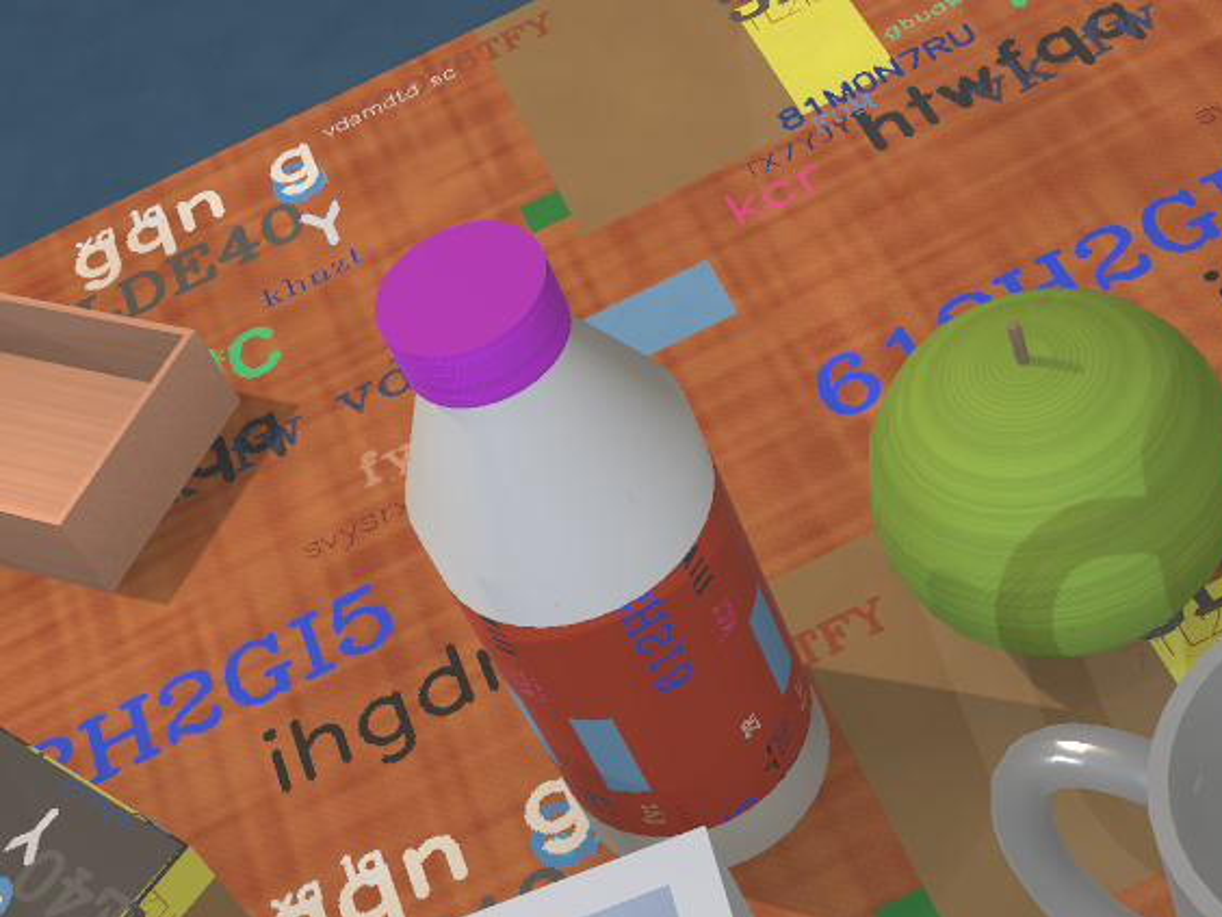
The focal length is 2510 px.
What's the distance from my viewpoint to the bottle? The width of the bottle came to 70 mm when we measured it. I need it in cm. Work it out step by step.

Physical size = 7.0 cm (your figure)
Edges: (462, 610), (722, 480)
Apparent size = sqrt((722 - 462)^2 + (610 - 480)^2) = 291 px
Distance = focal length * physical size / apparent size = 2510 * 7.0 / 291 = 60.4 cm
